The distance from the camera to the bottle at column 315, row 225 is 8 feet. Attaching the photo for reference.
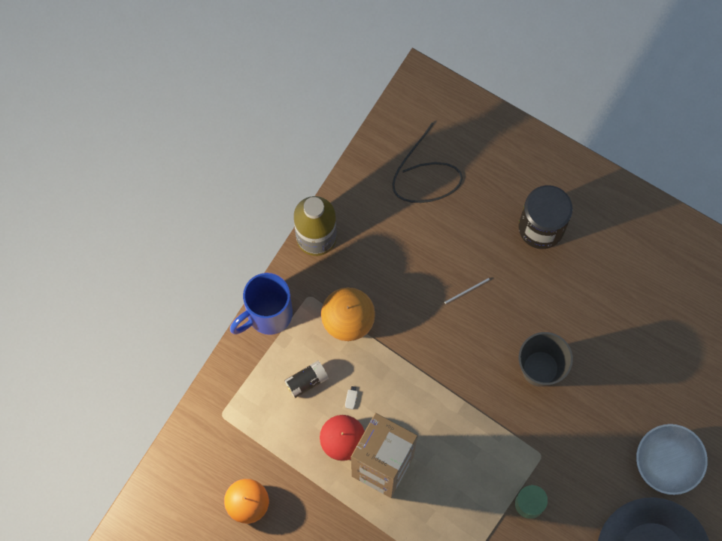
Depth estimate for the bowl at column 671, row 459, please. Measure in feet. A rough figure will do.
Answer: 8 feet
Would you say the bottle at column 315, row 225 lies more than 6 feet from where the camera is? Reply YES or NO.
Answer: YES
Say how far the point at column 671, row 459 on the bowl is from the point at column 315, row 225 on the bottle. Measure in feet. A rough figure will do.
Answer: 2 feet
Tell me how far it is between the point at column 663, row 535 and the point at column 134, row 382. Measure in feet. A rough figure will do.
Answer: 4 feet
